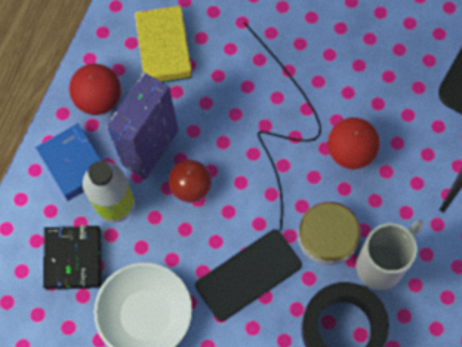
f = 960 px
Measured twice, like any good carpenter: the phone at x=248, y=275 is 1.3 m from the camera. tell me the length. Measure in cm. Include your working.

Distance ~ 130.0 cm, as given
Endpoints: (206, 303), (290, 246)
Apparent size = sqrt((290 - 206)**2 + (303 - 246)**2) = 102 px
Actual size = distance * apparent size / focal length = 130.0 * 102 / 960 = 13.8 cm
